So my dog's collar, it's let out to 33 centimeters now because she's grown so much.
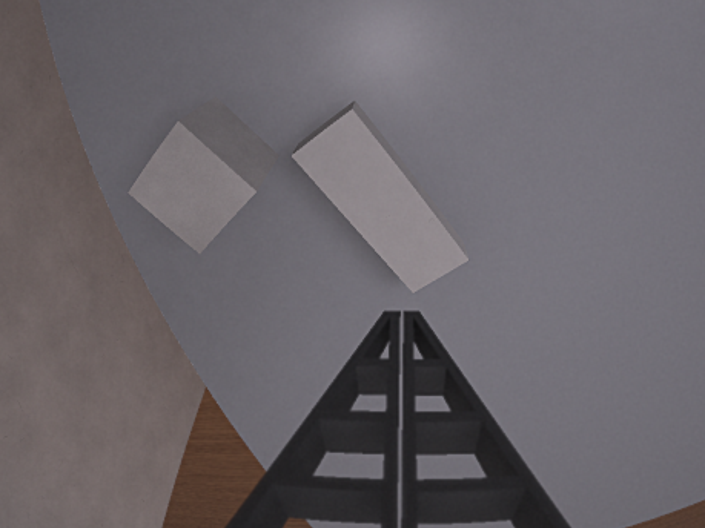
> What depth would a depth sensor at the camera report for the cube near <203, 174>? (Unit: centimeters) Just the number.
16.2
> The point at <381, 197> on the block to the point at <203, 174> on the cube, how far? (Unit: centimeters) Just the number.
7.6
